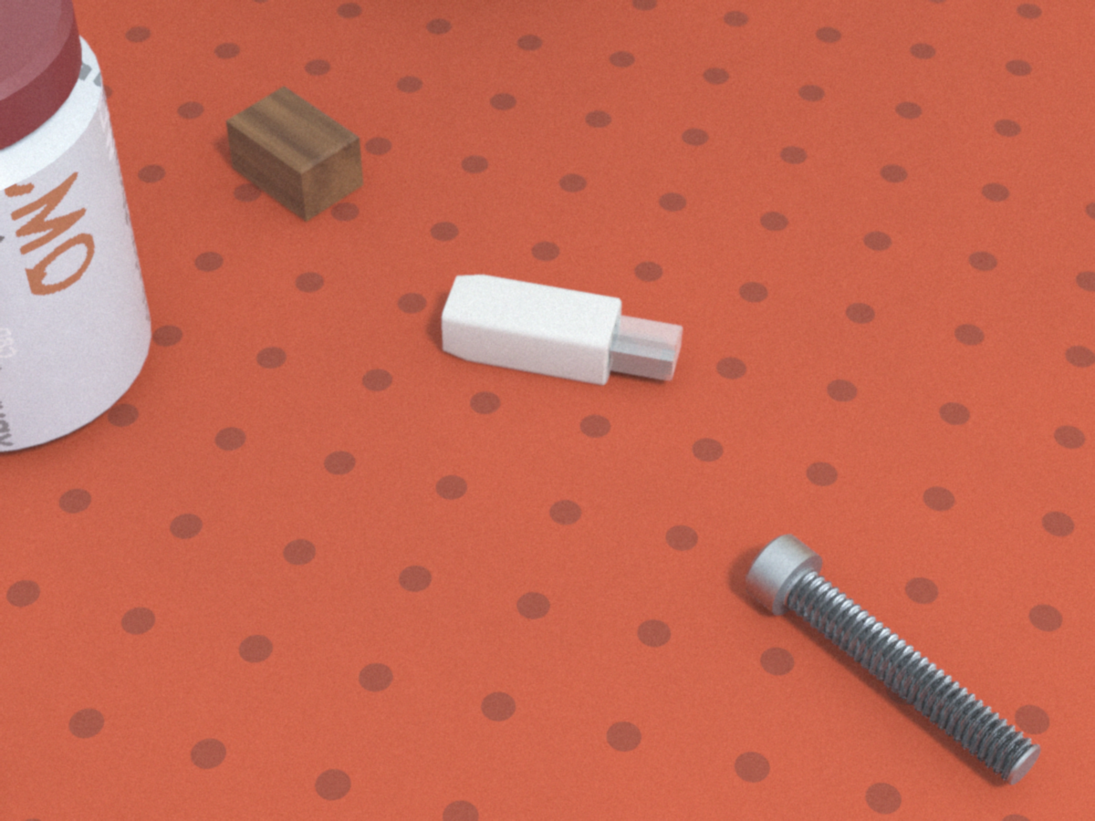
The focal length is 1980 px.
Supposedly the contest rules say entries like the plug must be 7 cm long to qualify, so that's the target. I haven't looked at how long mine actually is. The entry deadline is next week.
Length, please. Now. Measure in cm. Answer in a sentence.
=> The overall length of the plug works out to 5 cm.
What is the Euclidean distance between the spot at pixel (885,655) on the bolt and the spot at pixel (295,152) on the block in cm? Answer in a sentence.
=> Going straight from the spot at pixel (885,655) on the bolt to the spot at pixel (295,152) on the block covers 19 cm.
